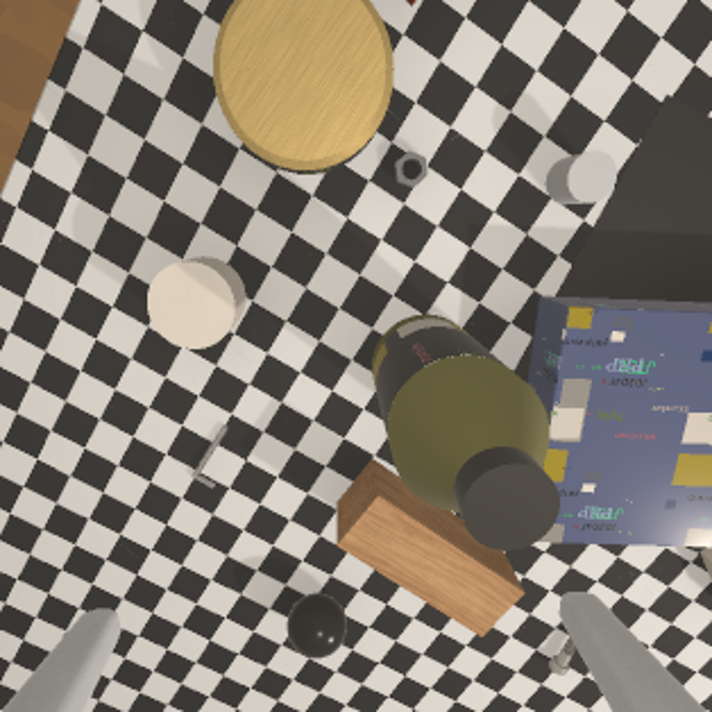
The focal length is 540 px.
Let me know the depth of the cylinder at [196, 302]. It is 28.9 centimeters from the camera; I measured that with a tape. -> 28.9 centimeters
